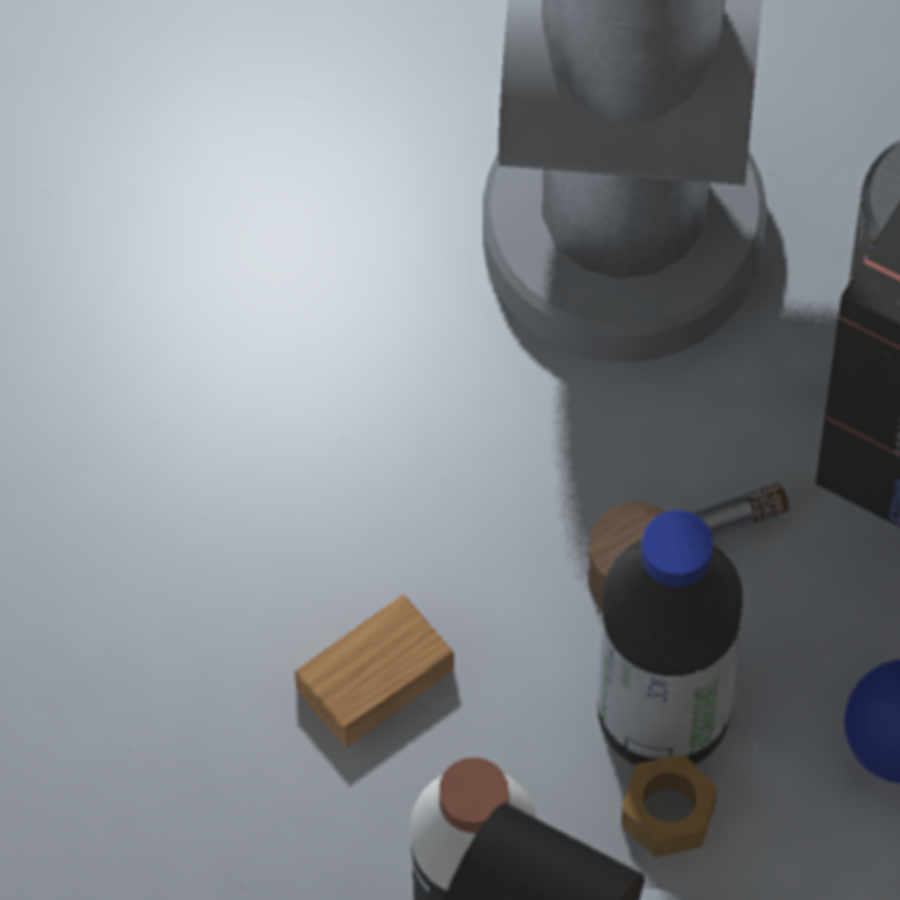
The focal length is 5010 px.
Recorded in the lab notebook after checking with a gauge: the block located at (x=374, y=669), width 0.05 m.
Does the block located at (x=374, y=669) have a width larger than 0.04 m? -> Yep.
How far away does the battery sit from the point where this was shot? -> 2.73 m.
